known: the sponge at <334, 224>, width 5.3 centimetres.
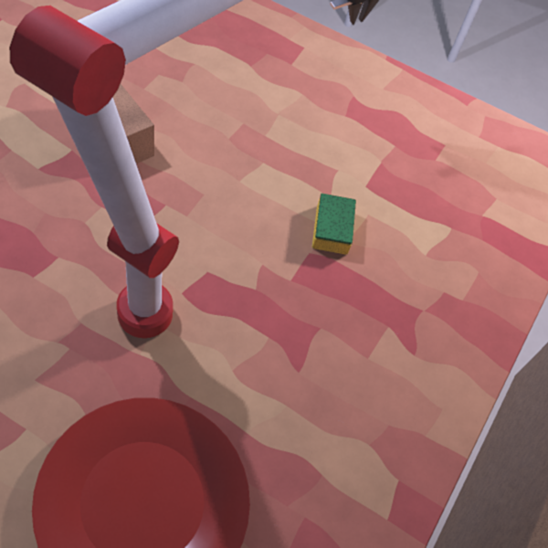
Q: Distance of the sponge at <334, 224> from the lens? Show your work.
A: Real size ~ 5.3 cm (as stated)
Opposite edges: (315, 220), (353, 227)
Apparent size = sqrt((353 - 315)**2 + (227 - 220)**2) = 39 px
Focal length ~ 720 px
Distance = focal length * real size / apparent size = 720 * 5.3 / 39 = 97.8 cm
